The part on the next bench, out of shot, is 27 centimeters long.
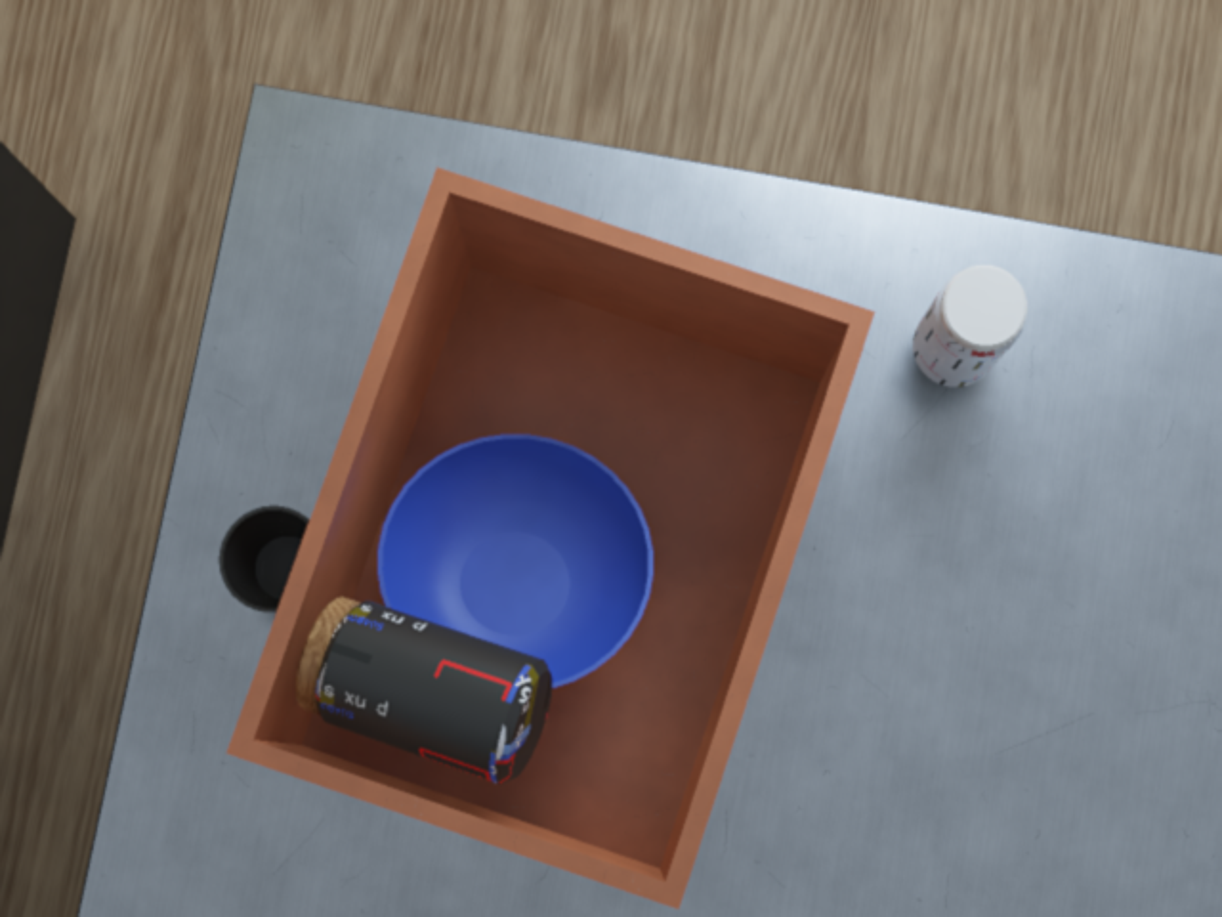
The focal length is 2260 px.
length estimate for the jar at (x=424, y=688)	16 centimeters
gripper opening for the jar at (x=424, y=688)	8 centimeters
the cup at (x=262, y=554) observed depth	165 centimeters
